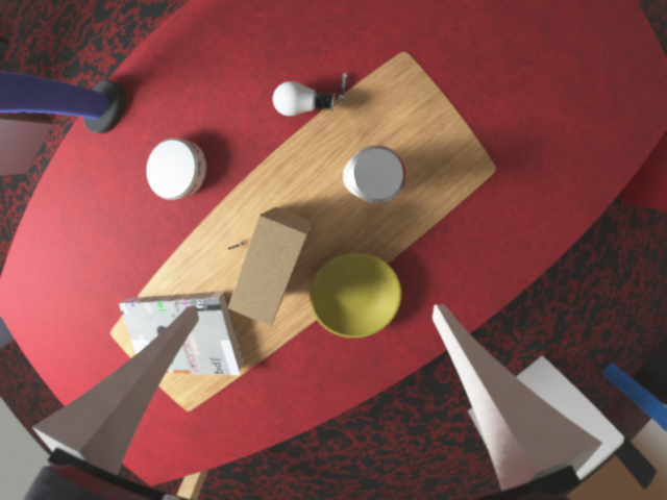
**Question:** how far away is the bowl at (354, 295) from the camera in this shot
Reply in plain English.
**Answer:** In camera coordinates, the bowl at (354, 295) has a depth of 0.421 m.

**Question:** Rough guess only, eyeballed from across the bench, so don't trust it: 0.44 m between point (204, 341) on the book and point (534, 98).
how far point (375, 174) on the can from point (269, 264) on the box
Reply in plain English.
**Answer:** A straight line from point (375, 174) on the can to point (269, 264) on the box would be 0.144 m long.

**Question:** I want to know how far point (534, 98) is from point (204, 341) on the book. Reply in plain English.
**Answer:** As the crow flies, point (204, 341) on the book to point (534, 98) is 0.644 m.

